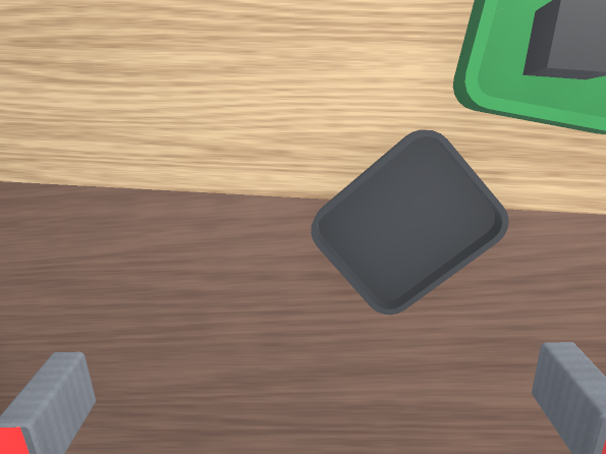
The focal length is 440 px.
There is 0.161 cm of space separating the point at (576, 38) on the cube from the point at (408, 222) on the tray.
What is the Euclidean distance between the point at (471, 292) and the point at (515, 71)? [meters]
0.172 meters
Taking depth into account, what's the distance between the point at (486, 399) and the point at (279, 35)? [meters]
0.346 meters
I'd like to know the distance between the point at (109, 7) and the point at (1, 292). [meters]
0.282 meters
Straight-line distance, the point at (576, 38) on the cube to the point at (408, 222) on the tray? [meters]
I think there's been a mix-up: it looks like 0.161 meters, not 0.161 cm.
